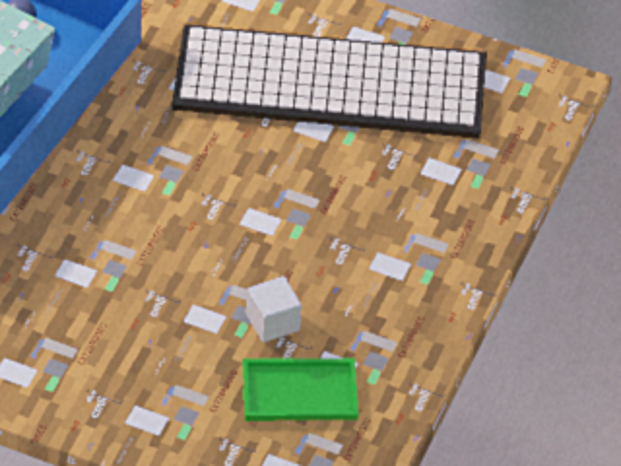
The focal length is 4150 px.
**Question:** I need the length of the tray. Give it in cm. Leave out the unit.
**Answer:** 12

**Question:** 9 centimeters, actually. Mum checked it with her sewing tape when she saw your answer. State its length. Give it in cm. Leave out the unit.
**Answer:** 9

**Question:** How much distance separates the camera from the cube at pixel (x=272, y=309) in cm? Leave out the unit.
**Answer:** 334

